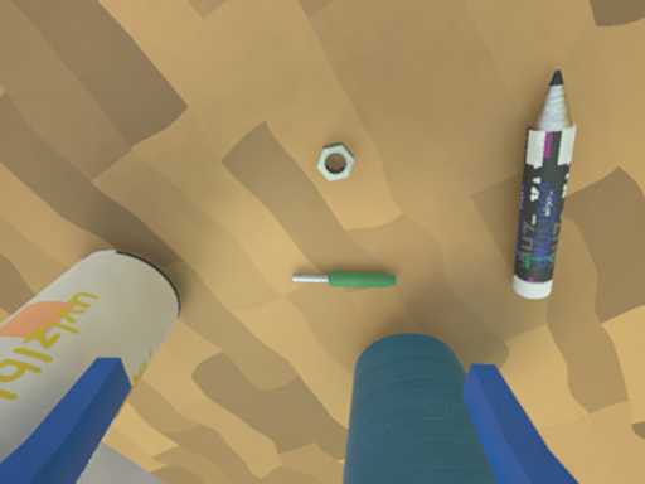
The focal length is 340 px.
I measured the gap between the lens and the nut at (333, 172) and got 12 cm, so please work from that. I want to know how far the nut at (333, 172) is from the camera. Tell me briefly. The z-distance from the camera to the nut at (333, 172) is 12 cm.
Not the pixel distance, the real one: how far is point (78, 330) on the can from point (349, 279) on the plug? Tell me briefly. From point (78, 330) on the can to point (349, 279) on the plug it is 9.2 cm.
